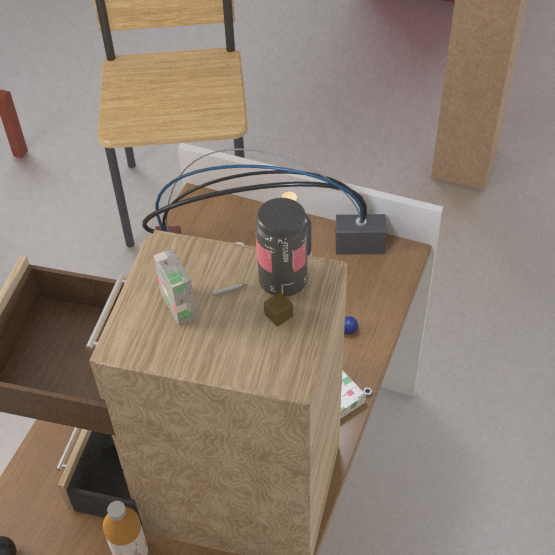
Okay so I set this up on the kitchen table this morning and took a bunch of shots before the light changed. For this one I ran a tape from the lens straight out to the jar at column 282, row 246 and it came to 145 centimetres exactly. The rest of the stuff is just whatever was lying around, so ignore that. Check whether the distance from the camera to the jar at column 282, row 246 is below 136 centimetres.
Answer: no
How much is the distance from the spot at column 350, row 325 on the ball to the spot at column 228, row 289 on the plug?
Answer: 71 centimetres
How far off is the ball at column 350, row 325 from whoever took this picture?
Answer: 221 centimetres
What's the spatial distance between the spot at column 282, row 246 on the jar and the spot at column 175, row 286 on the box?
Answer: 17 centimetres
